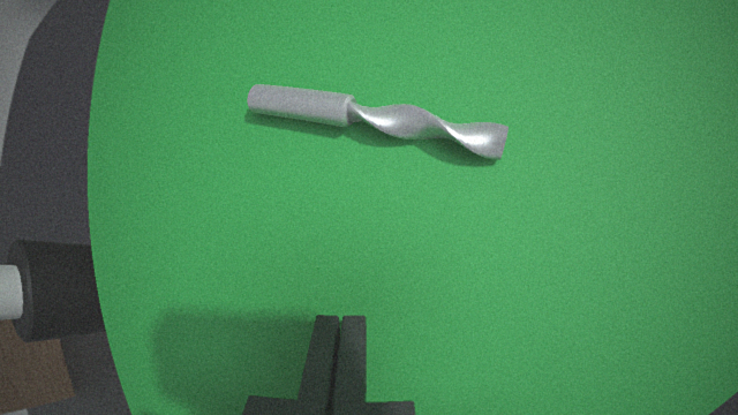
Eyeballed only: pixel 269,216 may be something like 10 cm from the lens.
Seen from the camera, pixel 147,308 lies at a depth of 14 cm.
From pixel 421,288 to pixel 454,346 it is 2 cm.
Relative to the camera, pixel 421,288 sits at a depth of 11 cm.
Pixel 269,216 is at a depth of 13 cm.
